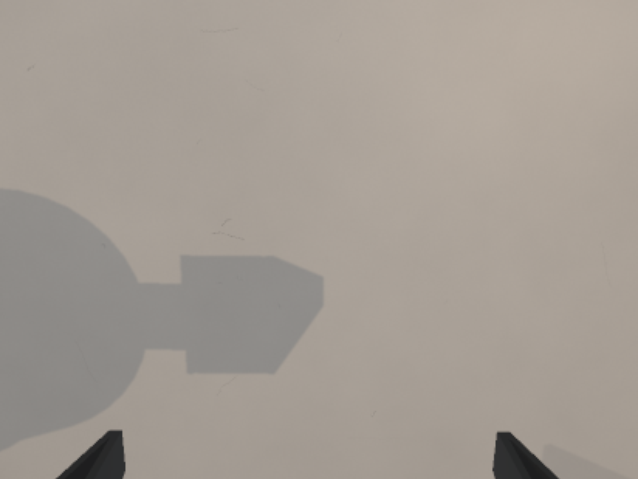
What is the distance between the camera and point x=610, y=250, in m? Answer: Approx. 0.241 m.
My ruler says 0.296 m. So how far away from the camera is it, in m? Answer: 0.296 m.
